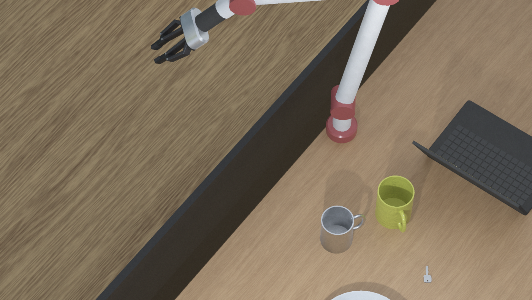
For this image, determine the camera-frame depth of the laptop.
~3.51 m
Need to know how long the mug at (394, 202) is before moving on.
~0.14 m
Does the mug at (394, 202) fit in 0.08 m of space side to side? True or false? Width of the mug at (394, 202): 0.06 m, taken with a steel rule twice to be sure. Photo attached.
True
